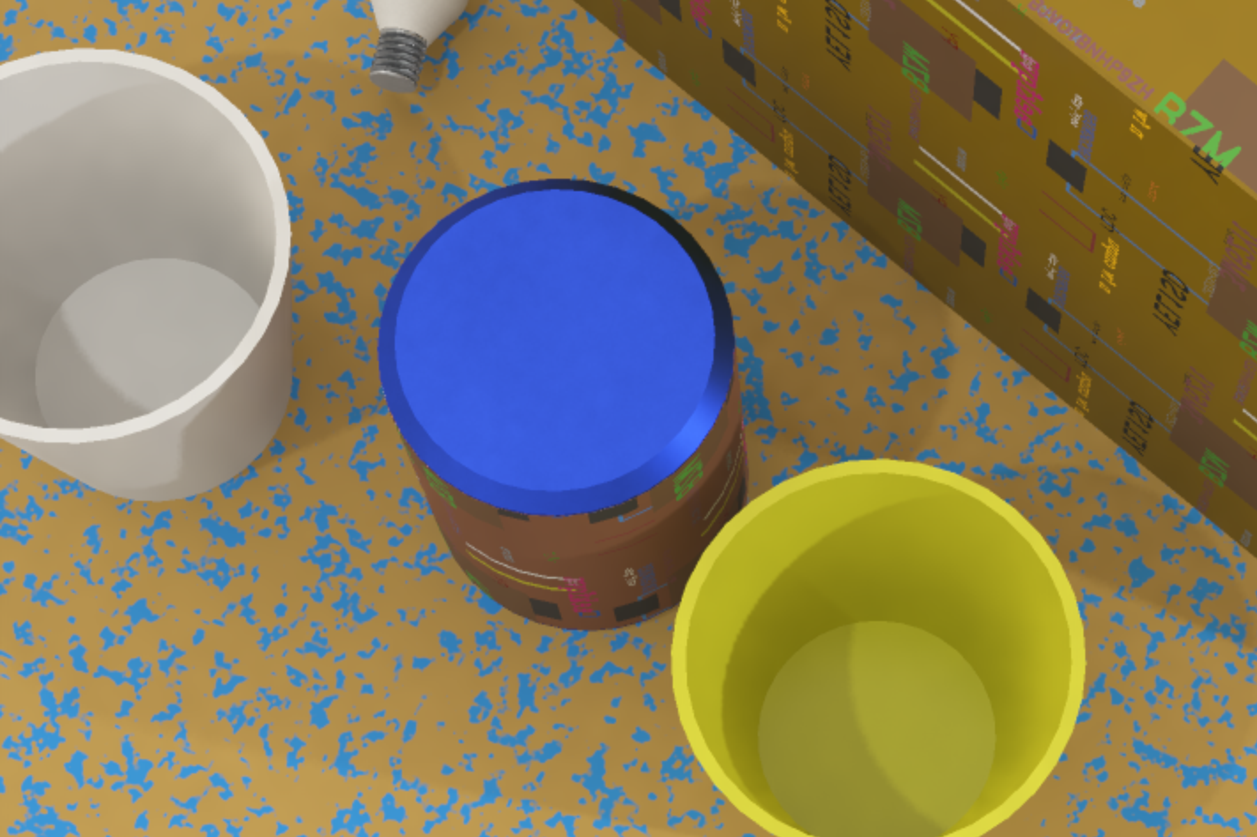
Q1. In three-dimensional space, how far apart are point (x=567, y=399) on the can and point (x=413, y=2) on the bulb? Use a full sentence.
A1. A string stretched from point (x=567, y=399) on the can to point (x=413, y=2) on the bulb would measure 16.1 centimetres.

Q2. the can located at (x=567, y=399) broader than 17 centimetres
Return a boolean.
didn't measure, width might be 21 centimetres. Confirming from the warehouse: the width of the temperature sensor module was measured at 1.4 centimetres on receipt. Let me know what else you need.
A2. false

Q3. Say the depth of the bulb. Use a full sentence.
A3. Seen from the camera, the bulb lies at a depth of 86.3 centimetres.

